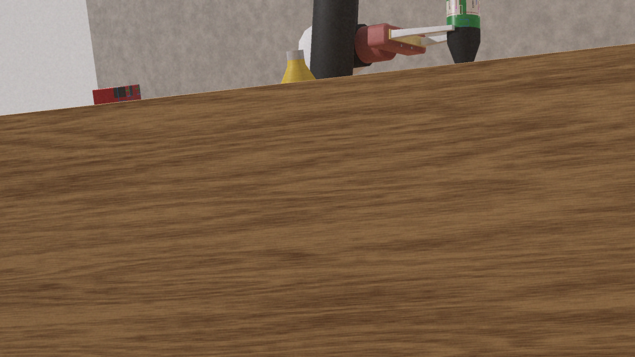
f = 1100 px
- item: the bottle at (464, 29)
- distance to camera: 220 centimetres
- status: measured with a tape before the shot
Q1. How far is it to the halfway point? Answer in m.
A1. 1.1 m.

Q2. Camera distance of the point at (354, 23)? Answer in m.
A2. 2.33 m.

